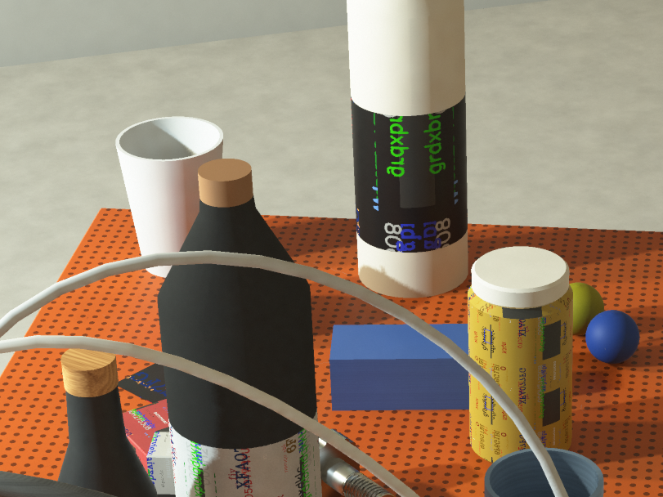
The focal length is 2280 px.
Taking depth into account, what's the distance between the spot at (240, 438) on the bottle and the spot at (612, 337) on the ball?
approximately 44 cm

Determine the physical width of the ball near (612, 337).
approximately 4 cm

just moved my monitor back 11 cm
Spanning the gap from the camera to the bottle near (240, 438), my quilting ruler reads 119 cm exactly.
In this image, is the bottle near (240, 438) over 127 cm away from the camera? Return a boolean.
false

